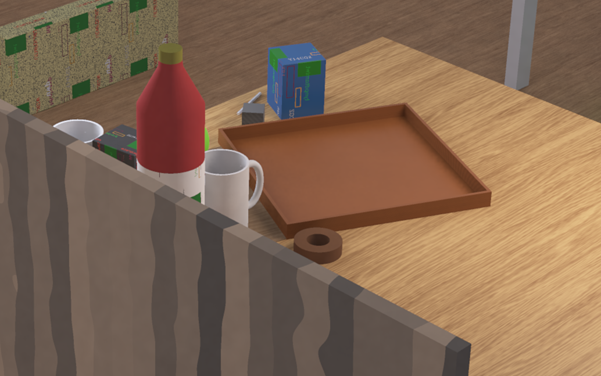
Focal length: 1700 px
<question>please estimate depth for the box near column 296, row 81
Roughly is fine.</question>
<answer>around 2.6 metres</answer>
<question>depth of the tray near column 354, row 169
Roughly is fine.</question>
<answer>around 2.5 metres</answer>
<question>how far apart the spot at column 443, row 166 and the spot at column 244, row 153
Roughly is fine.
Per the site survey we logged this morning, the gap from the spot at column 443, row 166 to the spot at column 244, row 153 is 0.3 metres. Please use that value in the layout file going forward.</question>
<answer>0.3 metres</answer>
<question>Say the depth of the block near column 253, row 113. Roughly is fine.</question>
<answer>around 2.6 metres</answer>
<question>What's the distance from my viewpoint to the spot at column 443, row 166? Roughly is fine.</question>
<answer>around 2.6 metres</answer>
